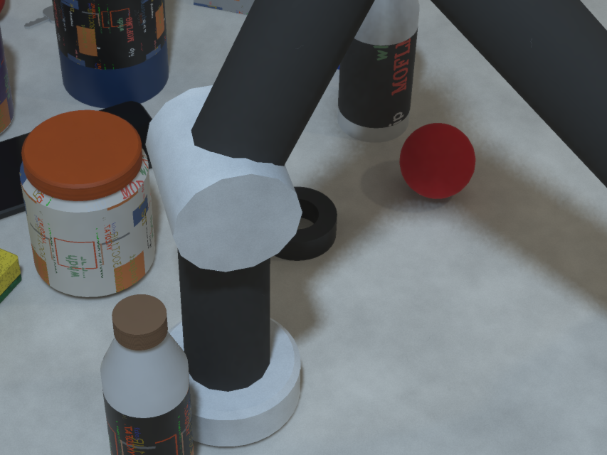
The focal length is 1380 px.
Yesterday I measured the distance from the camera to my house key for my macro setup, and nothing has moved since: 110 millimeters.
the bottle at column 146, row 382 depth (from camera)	766 millimeters.
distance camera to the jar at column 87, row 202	901 millimeters.
